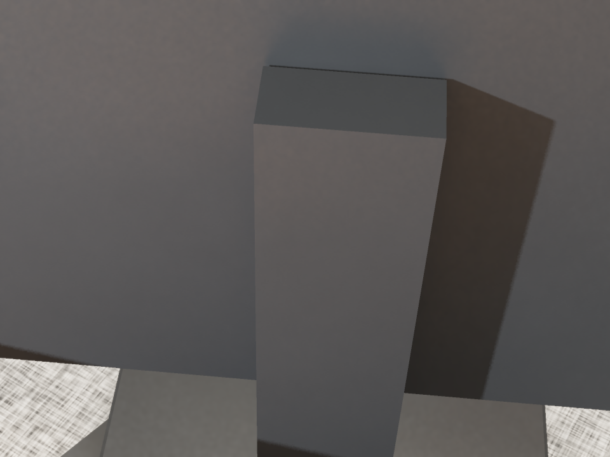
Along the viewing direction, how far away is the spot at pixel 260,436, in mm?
457 mm.

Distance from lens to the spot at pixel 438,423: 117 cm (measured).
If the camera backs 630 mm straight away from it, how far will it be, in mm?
1800 mm.

